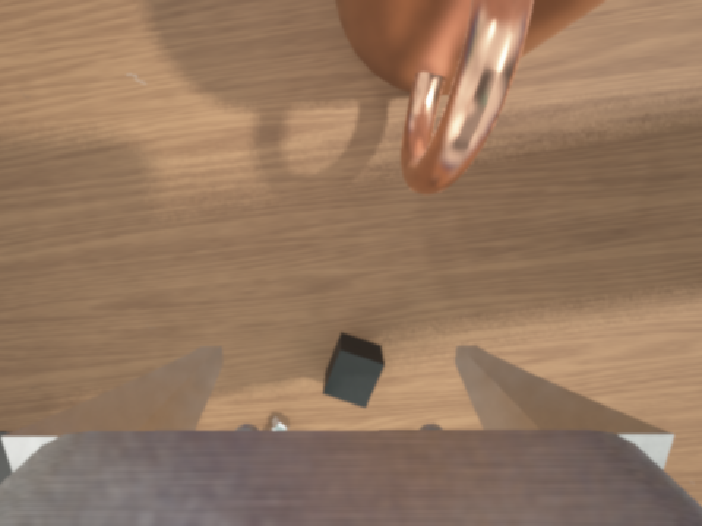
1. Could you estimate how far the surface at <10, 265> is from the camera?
15.4 centimeters.
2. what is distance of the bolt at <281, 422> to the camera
16.9 centimeters.
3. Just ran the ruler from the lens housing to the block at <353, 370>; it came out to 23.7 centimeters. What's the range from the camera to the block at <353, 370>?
23.7 centimeters.
